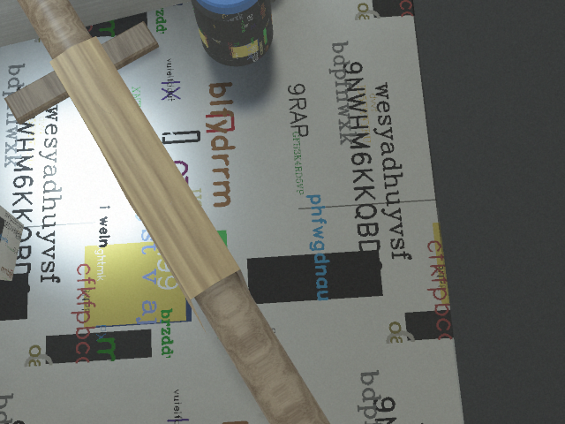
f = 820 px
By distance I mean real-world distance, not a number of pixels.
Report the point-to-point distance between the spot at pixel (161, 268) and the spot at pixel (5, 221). 14.8 cm
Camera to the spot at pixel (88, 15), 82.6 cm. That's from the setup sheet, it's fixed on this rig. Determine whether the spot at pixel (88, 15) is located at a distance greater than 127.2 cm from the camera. no
